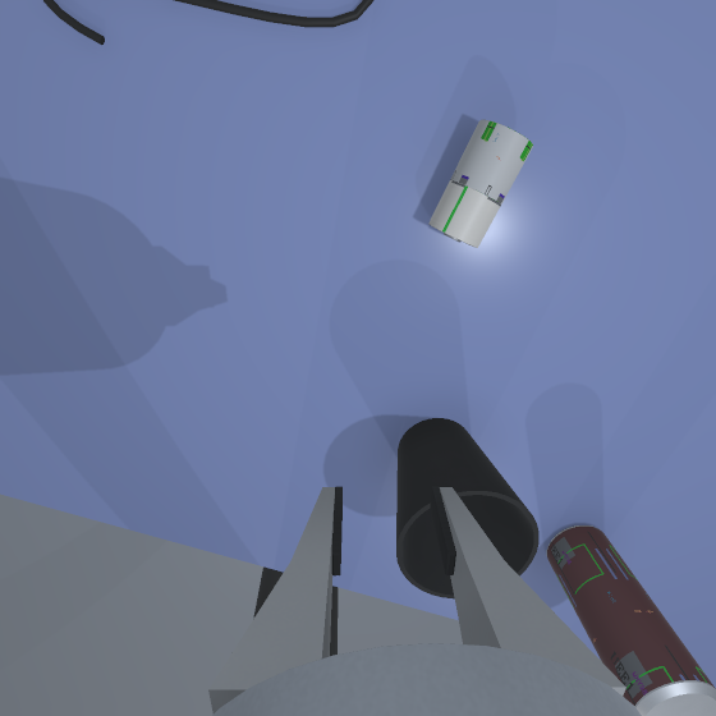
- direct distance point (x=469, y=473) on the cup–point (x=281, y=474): 15.8 centimeters
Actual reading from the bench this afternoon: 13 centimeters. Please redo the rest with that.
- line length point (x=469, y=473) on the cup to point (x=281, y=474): 13 centimeters
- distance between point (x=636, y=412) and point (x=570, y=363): 5.9 centimeters
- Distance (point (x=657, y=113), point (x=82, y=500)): 39.6 centimeters
